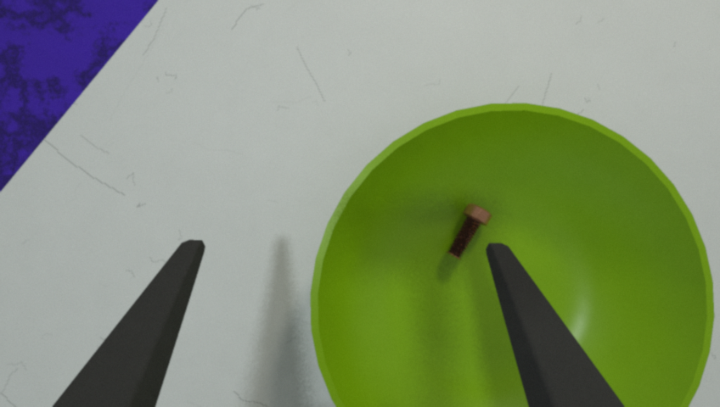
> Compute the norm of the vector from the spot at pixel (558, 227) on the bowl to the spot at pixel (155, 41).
approximately 0.219m
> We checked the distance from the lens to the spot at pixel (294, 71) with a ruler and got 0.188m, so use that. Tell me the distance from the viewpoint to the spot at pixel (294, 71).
0.188m
